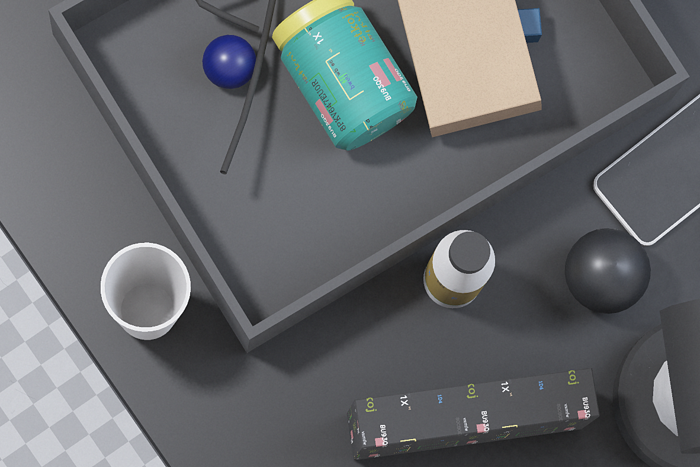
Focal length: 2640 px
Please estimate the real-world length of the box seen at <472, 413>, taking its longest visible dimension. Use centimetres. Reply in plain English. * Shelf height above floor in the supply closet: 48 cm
19 cm or so.

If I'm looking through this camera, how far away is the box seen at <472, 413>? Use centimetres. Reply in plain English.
The depth is 198 cm.

